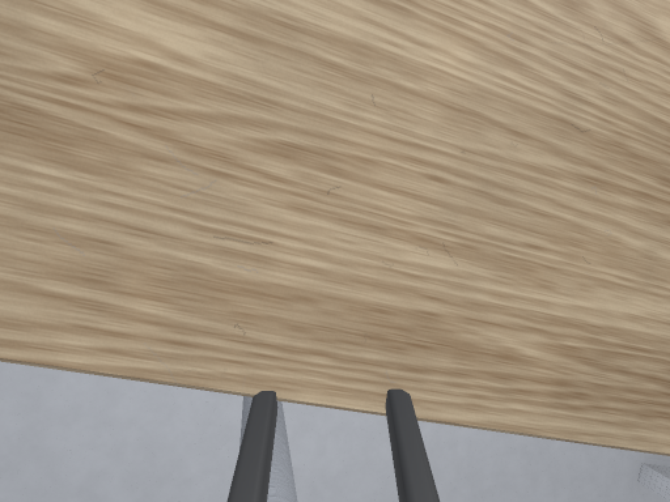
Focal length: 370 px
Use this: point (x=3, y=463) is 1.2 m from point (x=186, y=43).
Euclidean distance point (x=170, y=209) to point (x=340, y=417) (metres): 1.046
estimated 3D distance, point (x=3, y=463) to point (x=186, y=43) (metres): 1.2
